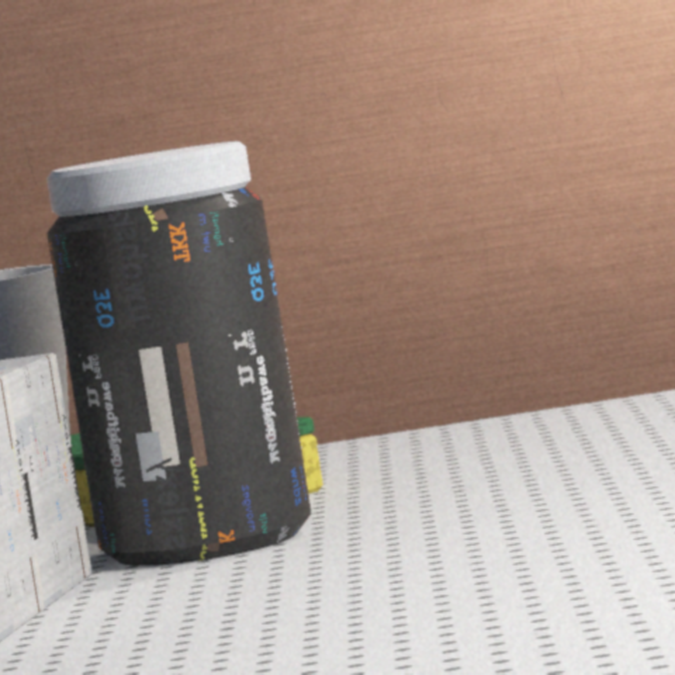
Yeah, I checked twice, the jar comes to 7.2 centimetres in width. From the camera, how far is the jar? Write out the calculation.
True size = 7.2 cm (your figure)
Edge pixels: (70, 374), (283, 340)
Apparent size = sqrt((283 - 70)**2 + (374 - 340)**2) = 216 px
Focal length ~ 3410 px
Distance = focal length * true size / apparent size = 3410 * 7.2 / 216 = 113.7 cm
